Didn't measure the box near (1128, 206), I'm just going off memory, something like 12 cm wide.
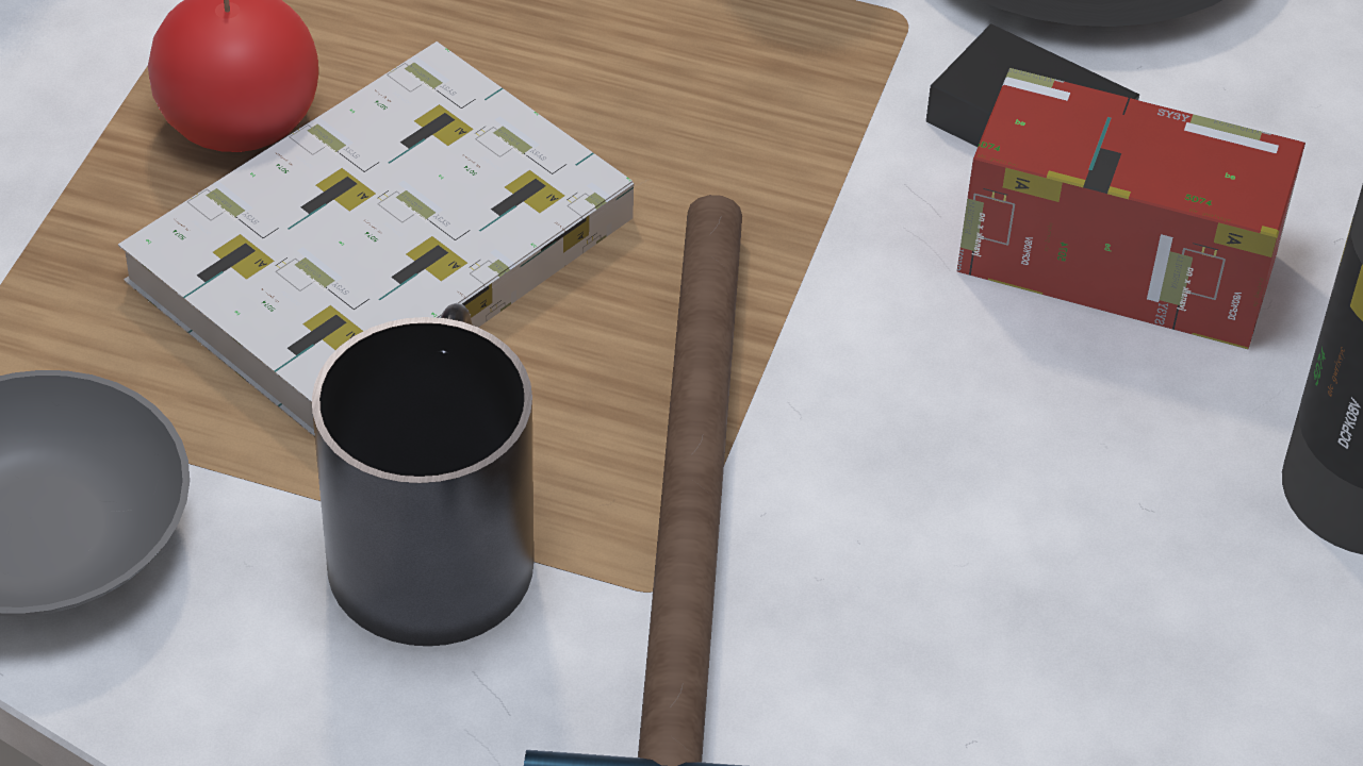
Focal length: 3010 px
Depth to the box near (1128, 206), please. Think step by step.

True span ≈ 9.4 cm
Edge pixels: (1098, 309), (1151, 103)
Apparent span = sqrt((1151 - 1098)^2 + (309 - 103)^2) = 213 px
Distance from the camera = focal length * true span / apparent span = 3010 * 9.4 / 213 = 132.8 cm
